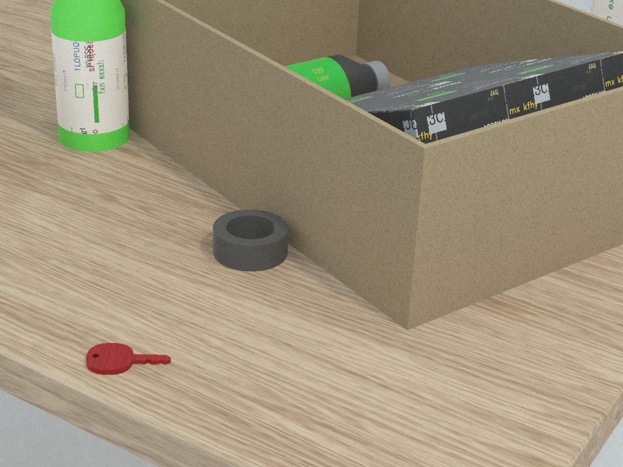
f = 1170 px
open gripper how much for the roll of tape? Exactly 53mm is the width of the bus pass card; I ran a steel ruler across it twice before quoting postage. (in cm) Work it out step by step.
Distance from the camera ≈ 75.8 cm
Opposite edges: (213, 240), (287, 240)
Size in the image = 287 - 213 = 74 px
Physical size = distance from the camera × size in the image / focal length = 75.8 × 74 / 1170 = 4.8 cm
